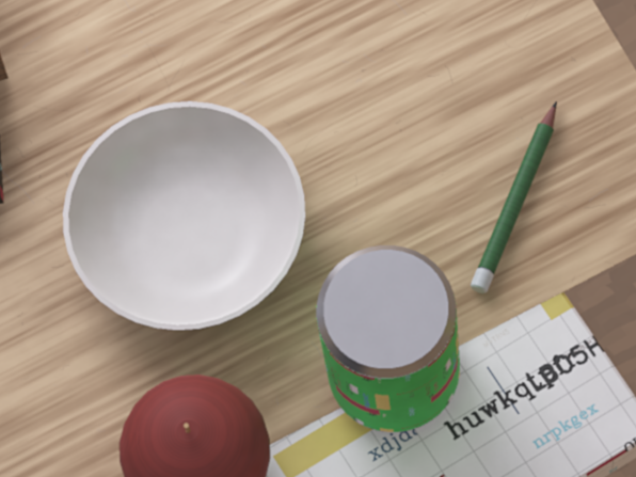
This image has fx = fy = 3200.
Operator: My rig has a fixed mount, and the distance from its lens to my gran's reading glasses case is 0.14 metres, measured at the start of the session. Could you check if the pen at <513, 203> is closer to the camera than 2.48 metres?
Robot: Yep.
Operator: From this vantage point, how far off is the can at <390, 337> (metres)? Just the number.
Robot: 1.68
